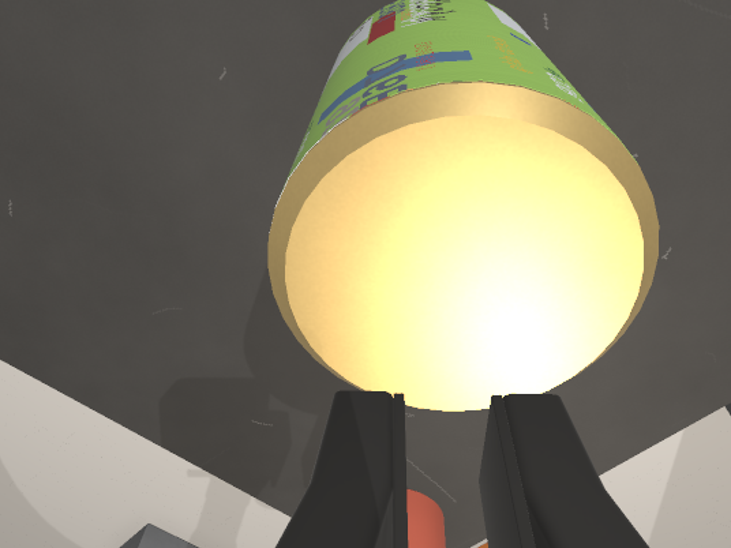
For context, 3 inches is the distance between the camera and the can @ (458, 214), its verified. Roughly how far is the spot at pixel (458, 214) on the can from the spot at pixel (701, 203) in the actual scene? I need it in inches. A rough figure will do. 5 inches
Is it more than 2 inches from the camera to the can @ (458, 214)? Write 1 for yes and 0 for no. 1
